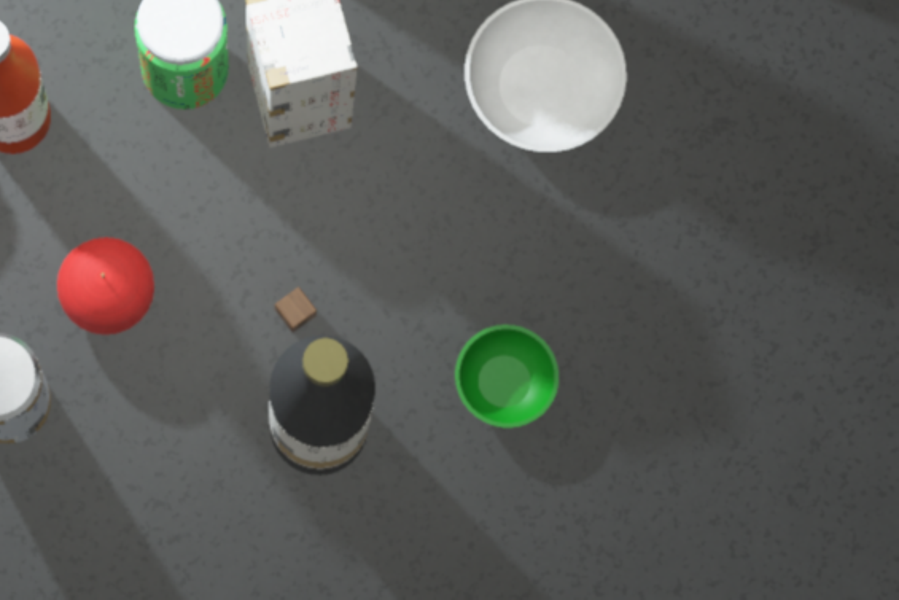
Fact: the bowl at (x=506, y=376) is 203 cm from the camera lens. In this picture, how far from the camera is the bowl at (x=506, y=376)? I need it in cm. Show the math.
Distance from the camera ≈ 203.0 cm (from the question)
No estimate is needed, so the answer is 203.0 cm.
